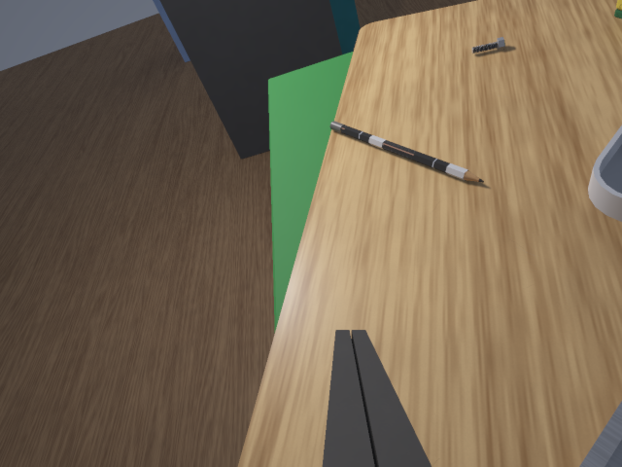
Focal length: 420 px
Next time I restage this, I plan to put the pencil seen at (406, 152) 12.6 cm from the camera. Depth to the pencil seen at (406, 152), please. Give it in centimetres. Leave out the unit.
31

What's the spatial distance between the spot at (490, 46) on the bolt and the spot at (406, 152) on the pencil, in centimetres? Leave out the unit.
15.3

